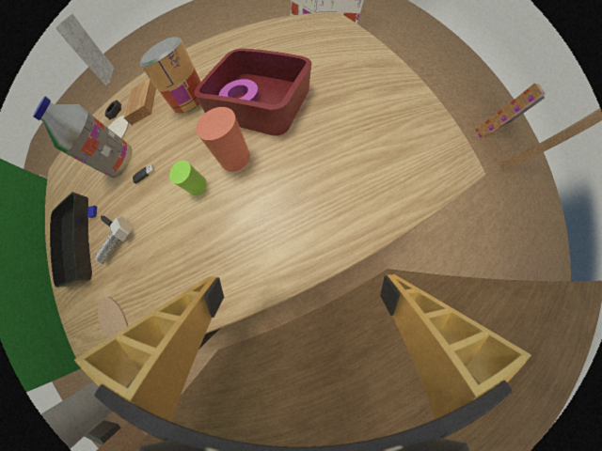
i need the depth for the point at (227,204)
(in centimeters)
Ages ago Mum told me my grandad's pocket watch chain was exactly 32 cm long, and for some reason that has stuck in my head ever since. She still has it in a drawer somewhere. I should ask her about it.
23.8 cm or so.
